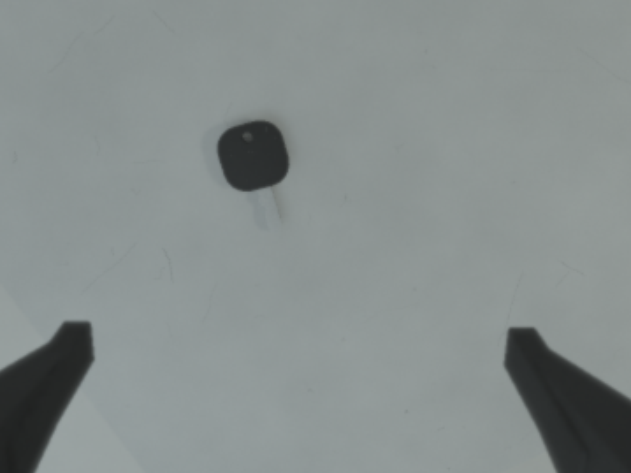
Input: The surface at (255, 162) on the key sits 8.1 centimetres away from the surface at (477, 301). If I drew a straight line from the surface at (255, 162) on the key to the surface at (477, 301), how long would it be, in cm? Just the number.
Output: 8.1
